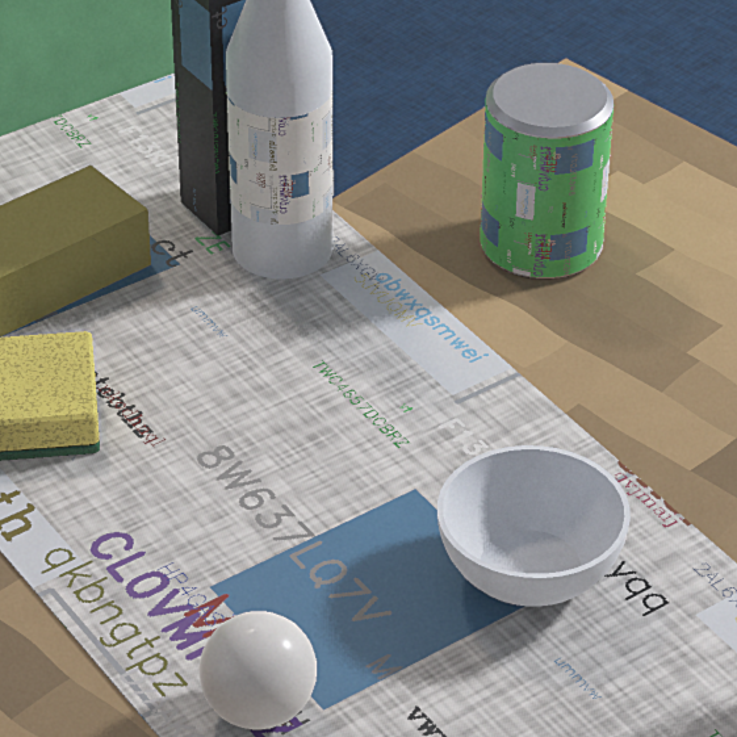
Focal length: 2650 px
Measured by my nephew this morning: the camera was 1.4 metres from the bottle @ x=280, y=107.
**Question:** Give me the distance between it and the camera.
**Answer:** 1.4 metres.

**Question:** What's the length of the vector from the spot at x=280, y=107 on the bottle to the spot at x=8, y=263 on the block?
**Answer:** 0.17 metres.

